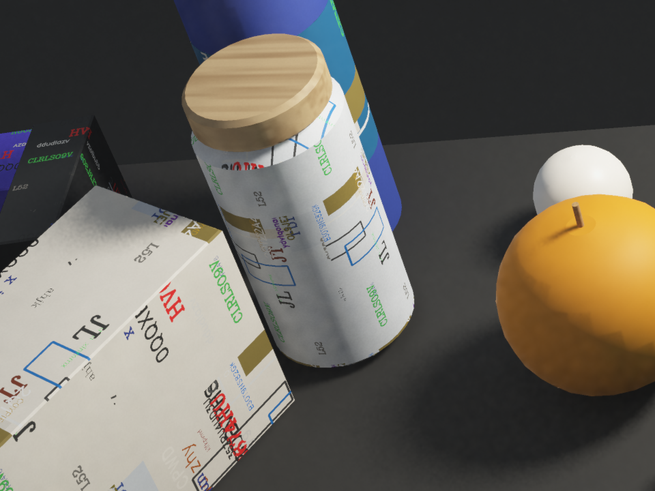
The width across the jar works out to 5.9 cm.
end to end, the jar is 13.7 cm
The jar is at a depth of 67.8 cm.
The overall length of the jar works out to 13.7 cm.
